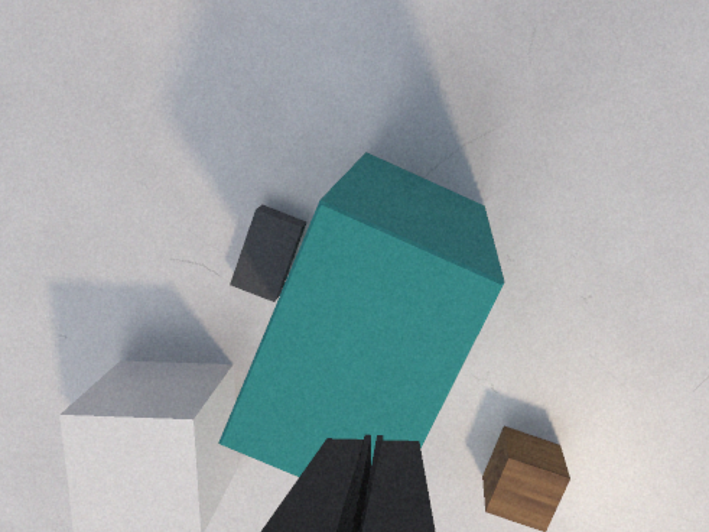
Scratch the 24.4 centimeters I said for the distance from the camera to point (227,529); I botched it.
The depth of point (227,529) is 31.7 centimeters.
